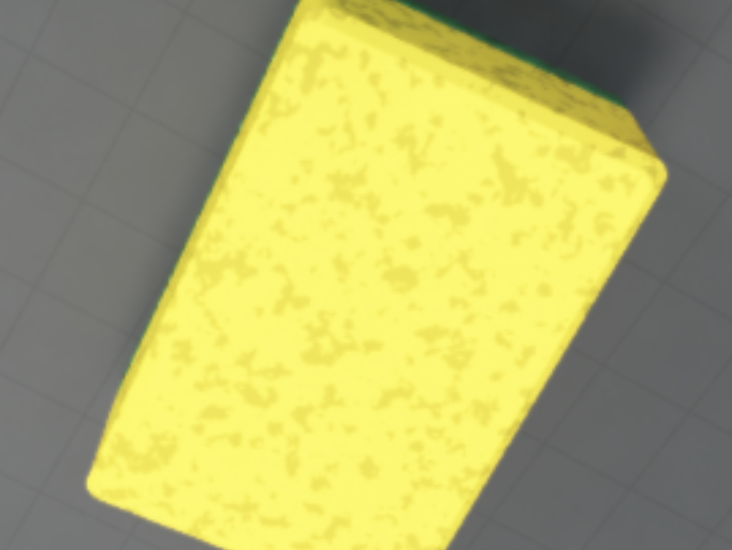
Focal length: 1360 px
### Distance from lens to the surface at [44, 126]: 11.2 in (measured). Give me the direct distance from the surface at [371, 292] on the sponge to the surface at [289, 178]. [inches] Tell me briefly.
It comes to 1.1 in.

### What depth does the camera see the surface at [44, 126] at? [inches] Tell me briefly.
Using the given value, 11.2 in.

